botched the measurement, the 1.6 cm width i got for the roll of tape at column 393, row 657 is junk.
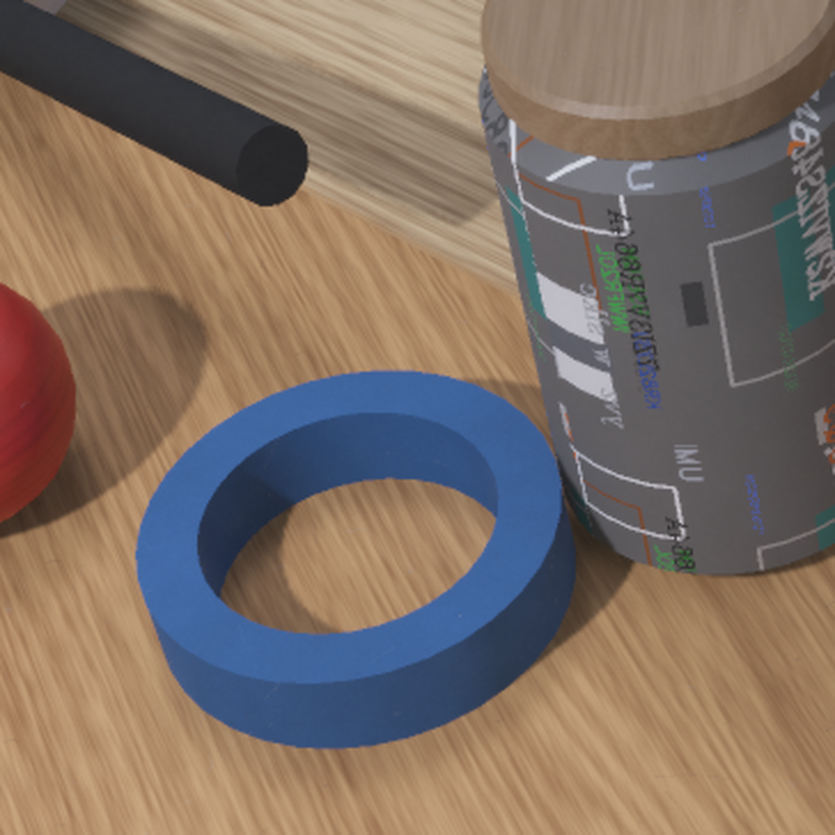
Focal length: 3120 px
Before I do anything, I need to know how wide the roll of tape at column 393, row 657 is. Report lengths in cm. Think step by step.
Depth ≈ 75.9 cm
Opposite edges: (149, 606), (565, 513)
Size in pixels = √((565 − 149)² + (606 − 513)²) = 426 px
Physical size = depth × size in pixels / focal length = 75.9 × 426 / 3120 = 10.4 cm
